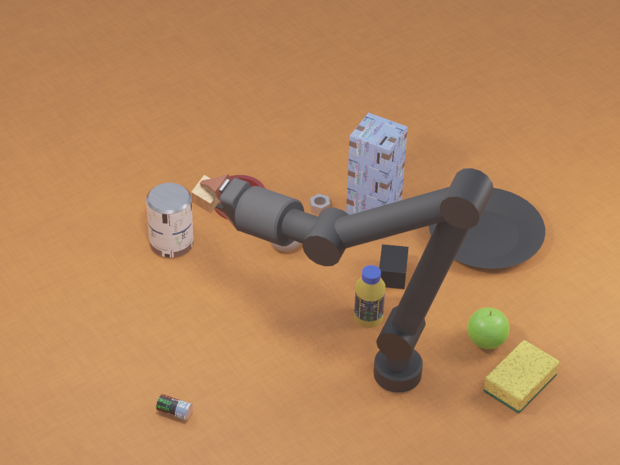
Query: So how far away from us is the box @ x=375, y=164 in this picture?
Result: The camera is separated from the box @ x=375, y=164 by 2.59 m.
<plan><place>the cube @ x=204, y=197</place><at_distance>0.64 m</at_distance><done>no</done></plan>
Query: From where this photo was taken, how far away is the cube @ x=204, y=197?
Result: The cube @ x=204, y=197 is at a depth of 2.35 m.
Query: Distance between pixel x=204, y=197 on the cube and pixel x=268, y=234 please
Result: The Euclidean distance from pixel x=204, y=197 on the cube to pixel x=268, y=234 measures 0.14 m.
